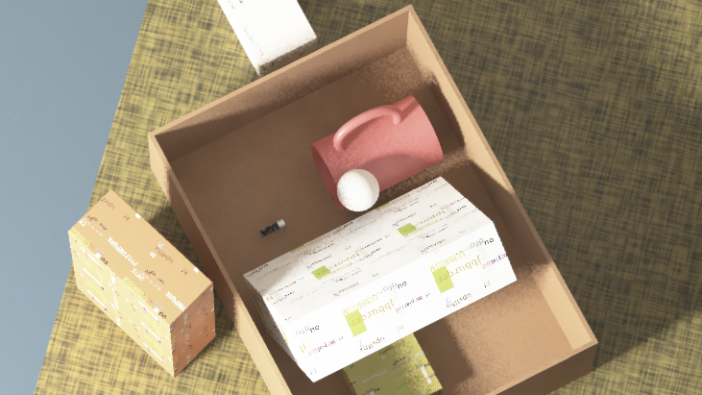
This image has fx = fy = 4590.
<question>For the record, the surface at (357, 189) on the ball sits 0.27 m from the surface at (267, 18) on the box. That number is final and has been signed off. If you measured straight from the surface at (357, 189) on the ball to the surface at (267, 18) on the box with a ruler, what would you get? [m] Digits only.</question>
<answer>0.27</answer>
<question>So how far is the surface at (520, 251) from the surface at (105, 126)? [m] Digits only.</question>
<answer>1.15</answer>
